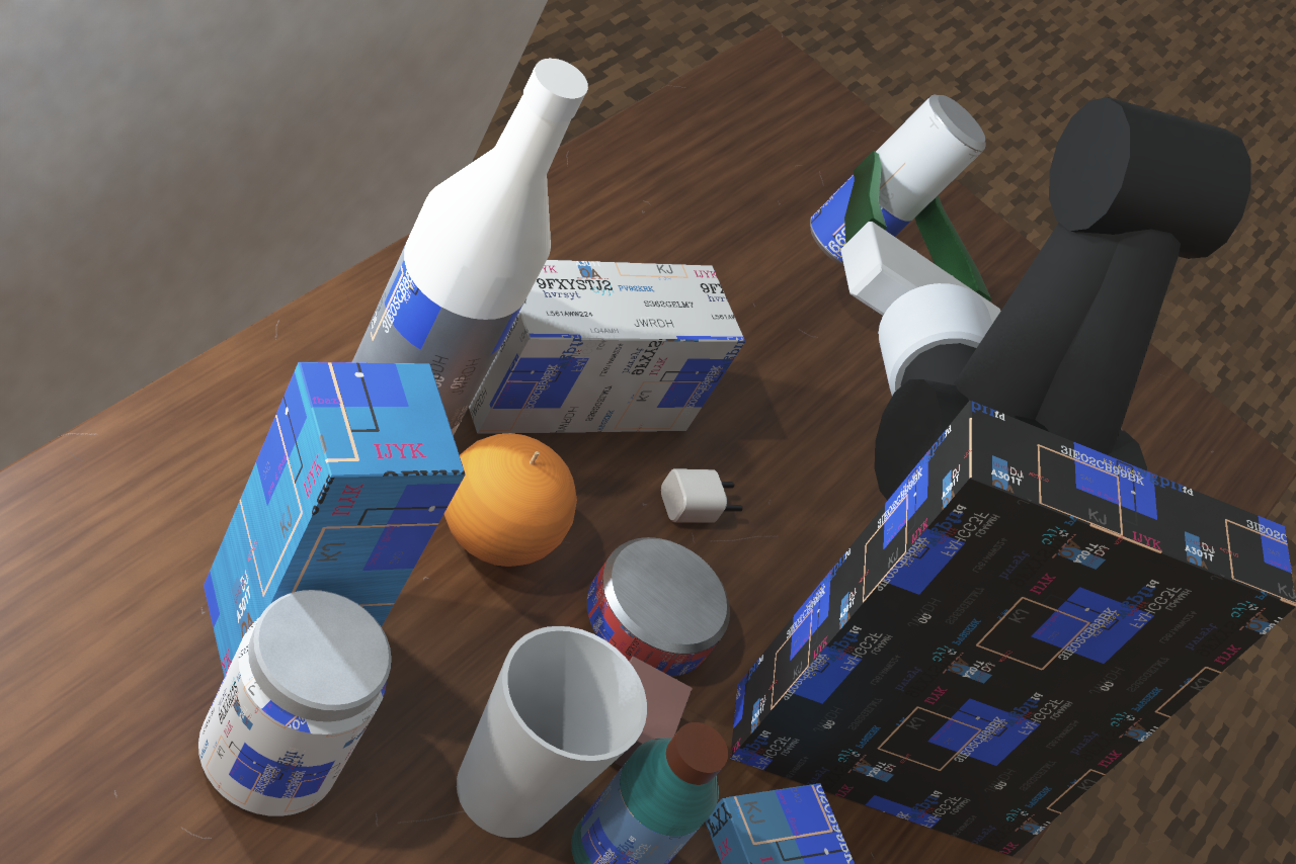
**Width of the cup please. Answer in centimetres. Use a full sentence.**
The true width of the cup is 7.5 cm.

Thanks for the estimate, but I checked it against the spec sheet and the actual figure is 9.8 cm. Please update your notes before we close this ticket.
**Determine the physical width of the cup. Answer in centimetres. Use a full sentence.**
The cup has a width of 9.8 cm.

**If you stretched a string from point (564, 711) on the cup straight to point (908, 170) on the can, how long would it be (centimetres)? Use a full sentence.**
Going straight from point (564, 711) on the cup to point (908, 170) on the can covers 64.7 cm.

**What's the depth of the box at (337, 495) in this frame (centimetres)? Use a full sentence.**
The box at (337, 495) has a depth from the camera of 124.4 cm.

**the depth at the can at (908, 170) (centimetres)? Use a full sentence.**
The can at (908, 170) is at a depth of 179.5 cm.

